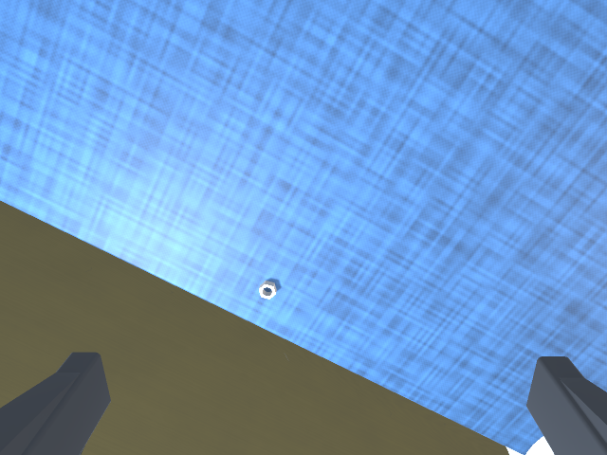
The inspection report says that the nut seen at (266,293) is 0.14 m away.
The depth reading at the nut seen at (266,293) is 0.14 m.
